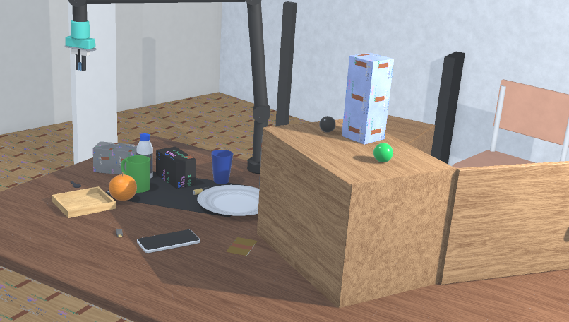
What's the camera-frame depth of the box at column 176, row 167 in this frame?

The camera is 2.08 m from the box at column 176, row 167.

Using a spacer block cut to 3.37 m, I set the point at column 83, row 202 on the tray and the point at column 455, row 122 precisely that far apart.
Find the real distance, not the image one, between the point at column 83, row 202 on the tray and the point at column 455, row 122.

I'll go with the given 3.37 m.

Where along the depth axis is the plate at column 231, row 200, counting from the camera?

2.04 m.

